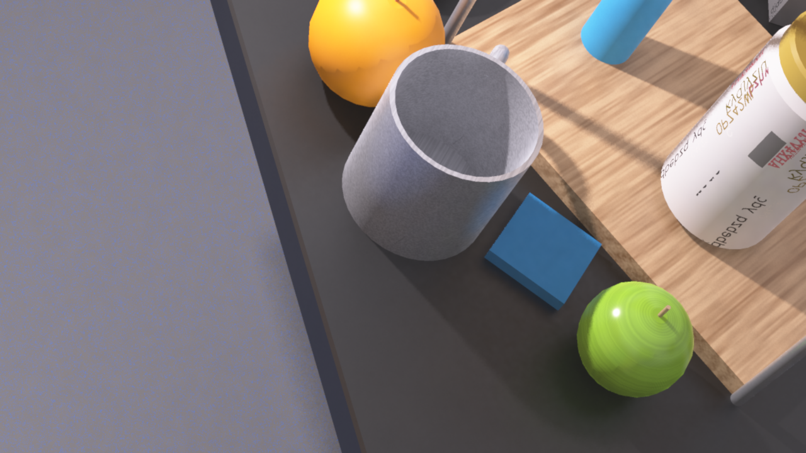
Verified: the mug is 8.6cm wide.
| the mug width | 8.6cm |
